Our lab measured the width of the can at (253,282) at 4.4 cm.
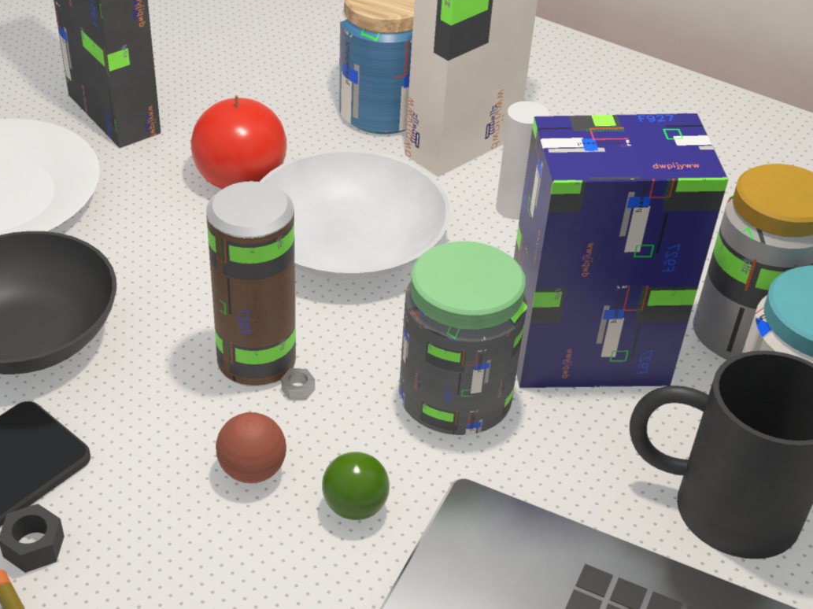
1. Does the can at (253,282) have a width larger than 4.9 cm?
No
